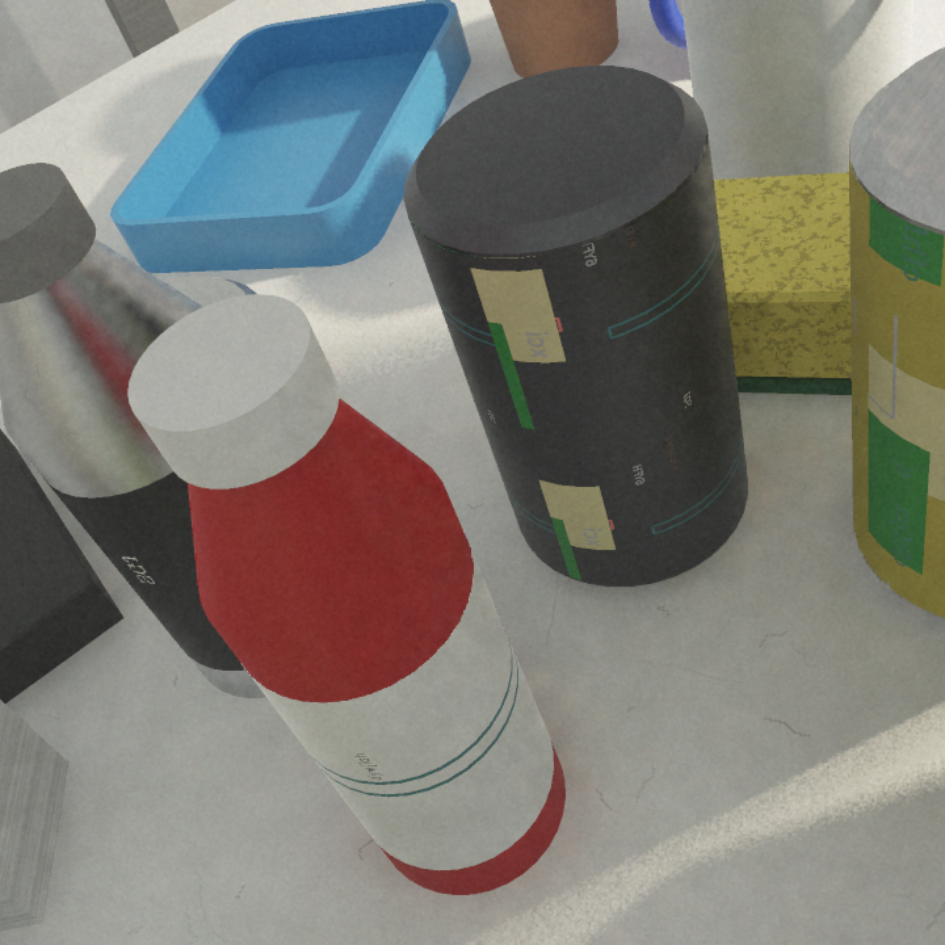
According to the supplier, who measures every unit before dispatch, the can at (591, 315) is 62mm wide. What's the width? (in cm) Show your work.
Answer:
Real size = 6.2 cm (given)
So the width is 6.2 cm.
